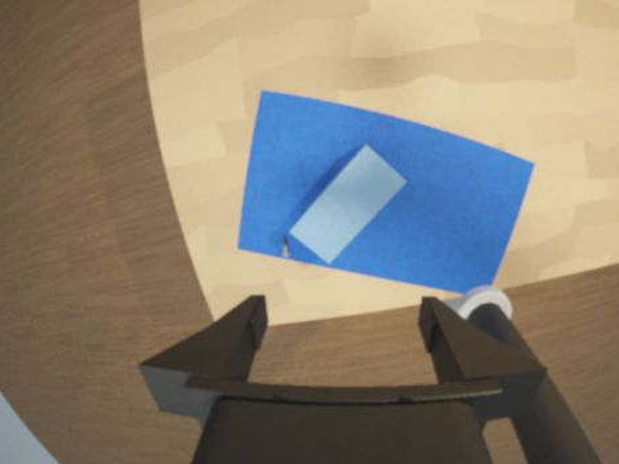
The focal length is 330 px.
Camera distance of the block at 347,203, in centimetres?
34.8 centimetres
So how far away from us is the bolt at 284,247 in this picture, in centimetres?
40.9 centimetres
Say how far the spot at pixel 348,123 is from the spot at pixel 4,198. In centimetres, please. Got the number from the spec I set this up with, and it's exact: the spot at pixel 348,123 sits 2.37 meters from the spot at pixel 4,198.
237 centimetres
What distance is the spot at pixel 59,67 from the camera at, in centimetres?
121.6 centimetres
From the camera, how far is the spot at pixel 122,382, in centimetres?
183.2 centimetres
